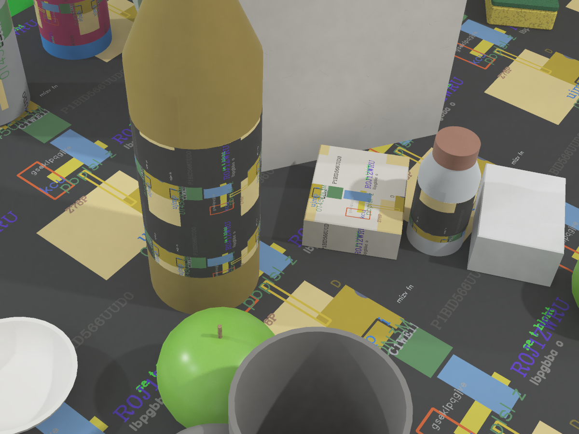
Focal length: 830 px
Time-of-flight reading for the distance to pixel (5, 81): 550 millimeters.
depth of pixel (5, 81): 550 millimeters
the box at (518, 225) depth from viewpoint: 485 millimeters
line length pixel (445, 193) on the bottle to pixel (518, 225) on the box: 52 millimeters
